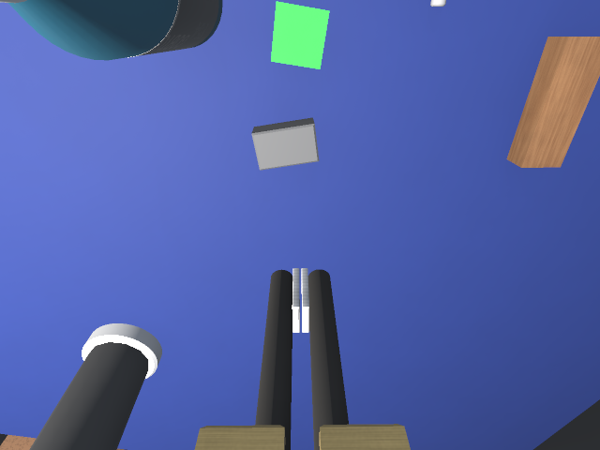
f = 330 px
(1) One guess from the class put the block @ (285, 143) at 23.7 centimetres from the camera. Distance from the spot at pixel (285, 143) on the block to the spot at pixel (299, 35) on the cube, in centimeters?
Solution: It comes to 7.9 centimetres.
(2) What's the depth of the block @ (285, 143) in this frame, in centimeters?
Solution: Roughly 26.8 centimetres from the viewpoint.
